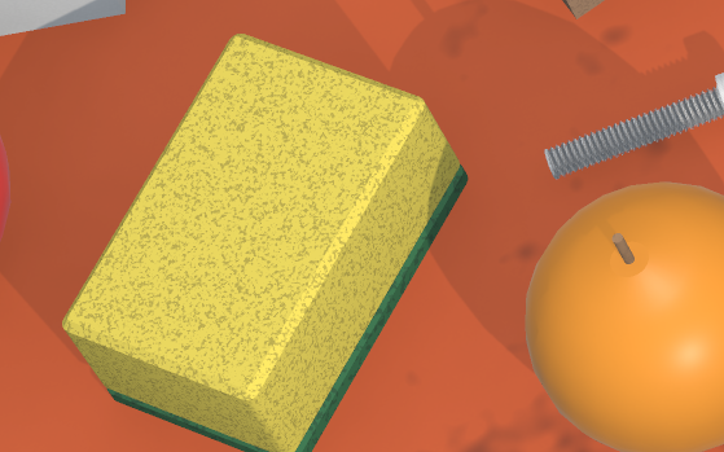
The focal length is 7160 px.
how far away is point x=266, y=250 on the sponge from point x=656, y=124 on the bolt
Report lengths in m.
0.1 m or so.

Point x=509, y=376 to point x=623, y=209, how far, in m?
About 0.07 m.

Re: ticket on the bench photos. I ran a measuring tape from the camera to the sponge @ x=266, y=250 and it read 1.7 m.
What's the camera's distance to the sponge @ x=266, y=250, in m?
You said it's 1.7 m.

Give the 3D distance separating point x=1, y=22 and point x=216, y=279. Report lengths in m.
Straight line: 0.13 m.

